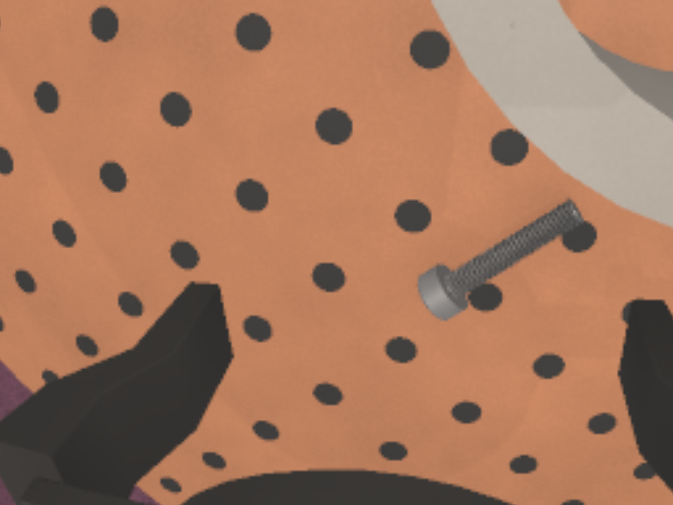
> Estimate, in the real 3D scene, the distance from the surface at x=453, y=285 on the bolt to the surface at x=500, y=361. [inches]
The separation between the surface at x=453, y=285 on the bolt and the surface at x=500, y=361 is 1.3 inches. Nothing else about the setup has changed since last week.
1.3 inches
